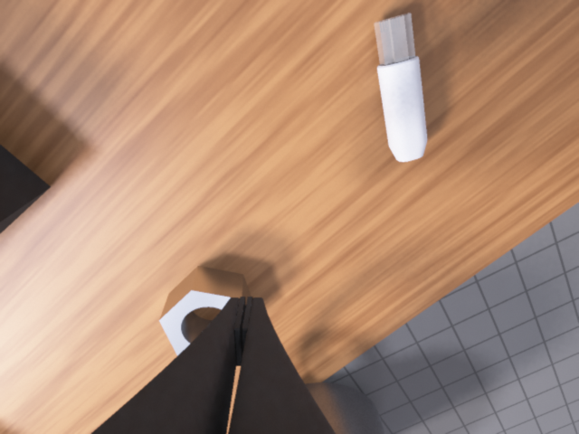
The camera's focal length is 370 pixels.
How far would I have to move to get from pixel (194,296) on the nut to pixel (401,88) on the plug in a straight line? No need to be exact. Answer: roughly 0.12 meters
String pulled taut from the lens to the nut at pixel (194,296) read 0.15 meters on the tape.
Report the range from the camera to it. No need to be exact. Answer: 0.15 meters
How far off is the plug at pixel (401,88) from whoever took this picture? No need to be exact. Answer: roughly 0.13 meters
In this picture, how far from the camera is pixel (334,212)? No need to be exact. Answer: roughly 0.16 meters
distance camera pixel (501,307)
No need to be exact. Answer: roughly 0.19 meters
